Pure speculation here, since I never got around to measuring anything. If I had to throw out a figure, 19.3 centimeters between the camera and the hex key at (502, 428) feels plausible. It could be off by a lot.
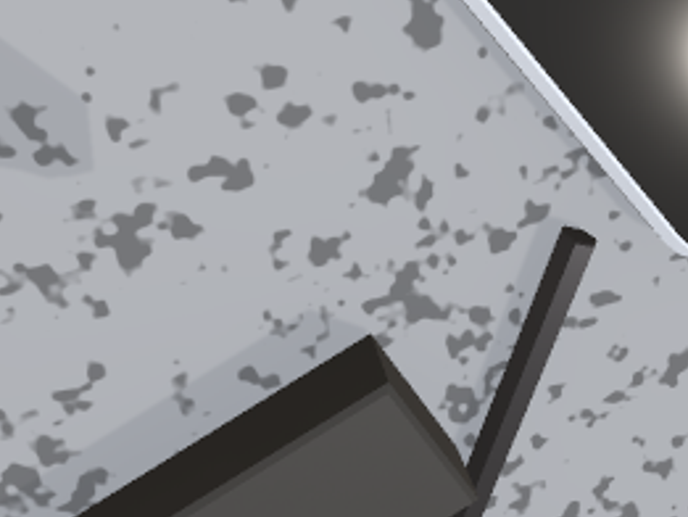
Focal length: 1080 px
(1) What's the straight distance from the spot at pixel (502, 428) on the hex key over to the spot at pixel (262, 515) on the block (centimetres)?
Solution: About 3.7 centimeters, straight-line.
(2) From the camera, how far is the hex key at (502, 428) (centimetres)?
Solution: 15.4 centimeters, roughly.
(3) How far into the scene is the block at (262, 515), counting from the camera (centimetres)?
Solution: Maybe 14.3 centimeters.
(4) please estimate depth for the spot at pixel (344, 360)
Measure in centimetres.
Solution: Depth: 14.6 centimeters.
